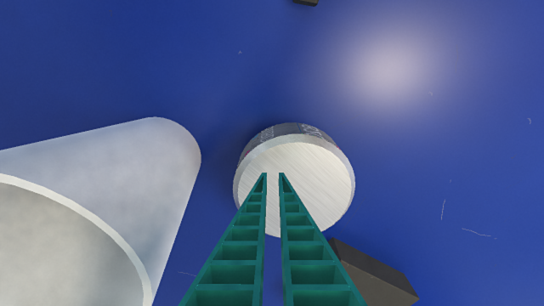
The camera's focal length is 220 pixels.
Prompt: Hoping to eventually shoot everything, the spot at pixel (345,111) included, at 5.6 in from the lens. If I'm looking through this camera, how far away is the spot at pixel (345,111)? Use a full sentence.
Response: Measured from the camera, the spot at pixel (345,111) is 6.3 in away.

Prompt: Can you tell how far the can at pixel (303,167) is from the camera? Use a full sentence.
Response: The can at pixel (303,167) sits 5.4 in from the camera.

